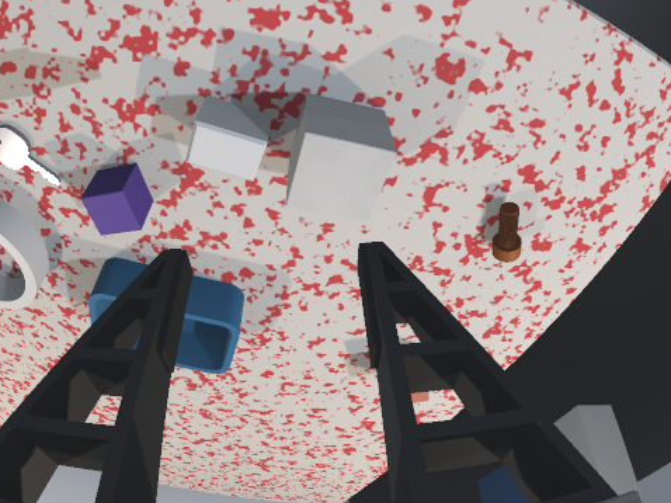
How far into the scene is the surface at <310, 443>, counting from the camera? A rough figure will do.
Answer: Relative to the camera, the surface at <310, 443> sits at a depth of 49cm.
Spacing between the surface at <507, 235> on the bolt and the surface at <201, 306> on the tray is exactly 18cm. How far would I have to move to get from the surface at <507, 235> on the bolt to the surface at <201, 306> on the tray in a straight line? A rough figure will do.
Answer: A string stretched from the surface at <507, 235> on the bolt to the surface at <201, 306> on the tray would measure 18cm.
